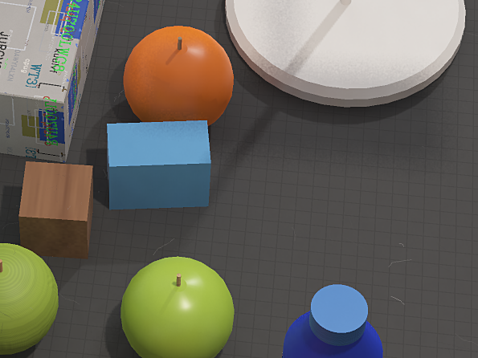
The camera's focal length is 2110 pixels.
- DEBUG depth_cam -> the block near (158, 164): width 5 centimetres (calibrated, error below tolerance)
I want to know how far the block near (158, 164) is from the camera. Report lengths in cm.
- 102 centimetres
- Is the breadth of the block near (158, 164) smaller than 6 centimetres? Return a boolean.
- true
